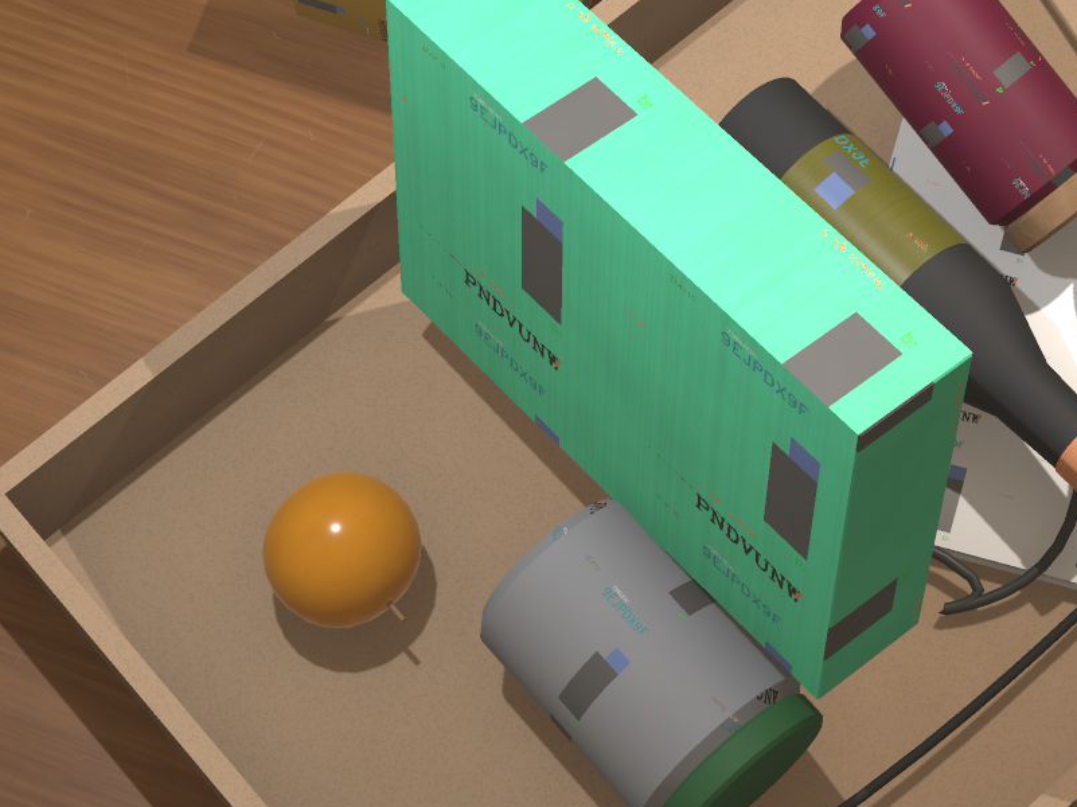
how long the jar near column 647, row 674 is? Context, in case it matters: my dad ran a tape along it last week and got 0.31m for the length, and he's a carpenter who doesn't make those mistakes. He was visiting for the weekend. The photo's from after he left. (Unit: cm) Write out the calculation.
Real size ≈ 31.0 cm (given)
There's nothing to calculate: the length is 31.0 cm.
